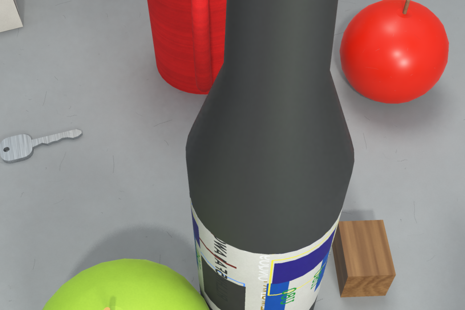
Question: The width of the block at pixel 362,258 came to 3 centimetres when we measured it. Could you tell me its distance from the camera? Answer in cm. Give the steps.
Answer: Actual size: about 3.0 cm (as stated)
Opposite edges: (335, 263), (390, 253)
Apparent size = sqrt((390 - 335)^2 + (263 - 253)^2) = 56 px
Focal length: about 570 px
Depth = focal length * actual size / apparent size = 570 * 3.0 / 56 = 30.5 cm
